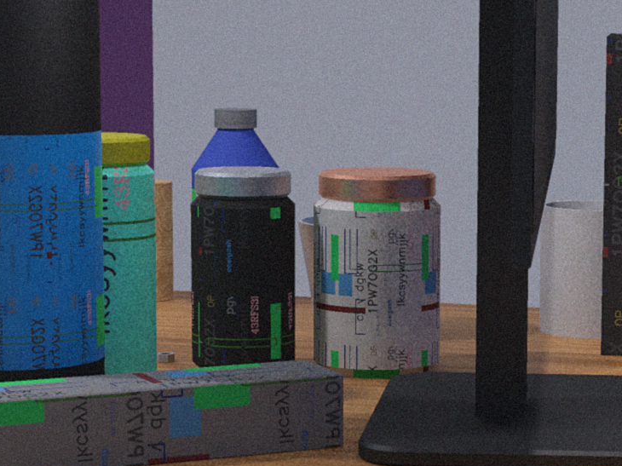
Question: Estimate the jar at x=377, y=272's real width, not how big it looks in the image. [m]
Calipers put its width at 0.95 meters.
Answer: It looks closer to 0.07 meters, so I'd double-check that 0.95 meters.

